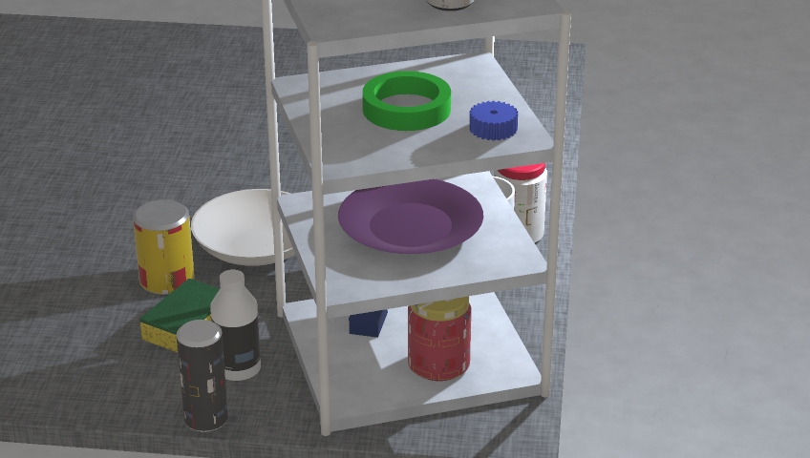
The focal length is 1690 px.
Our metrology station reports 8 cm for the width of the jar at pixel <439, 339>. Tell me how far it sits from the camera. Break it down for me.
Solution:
Actual size = 8.0 cm (your figure)
Edges: (408, 338), (470, 338)
Size in the image = 470 - 408 = 62 px
Depth = focal length * actual size / size in the image = 1690 * 8.0 / 62 = 218.1 cm
